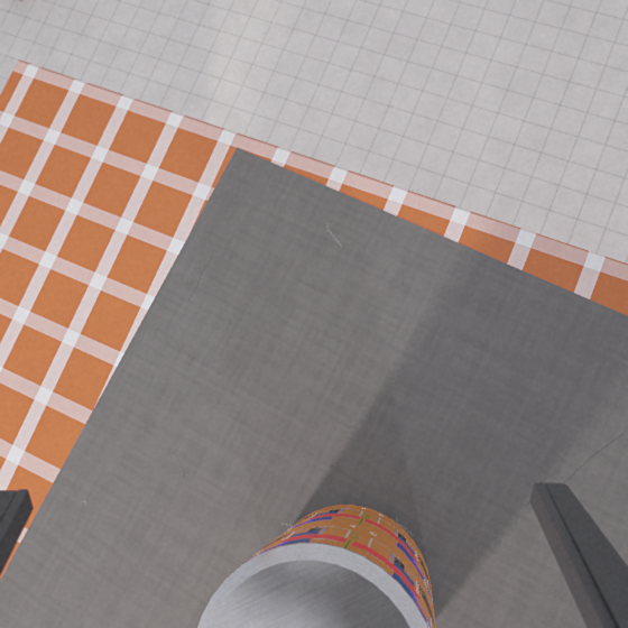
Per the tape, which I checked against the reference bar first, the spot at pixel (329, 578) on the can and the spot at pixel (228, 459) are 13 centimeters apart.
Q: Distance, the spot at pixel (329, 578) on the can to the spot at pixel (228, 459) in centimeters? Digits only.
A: 13
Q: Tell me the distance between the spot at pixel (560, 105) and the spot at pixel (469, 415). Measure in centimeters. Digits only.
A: 107
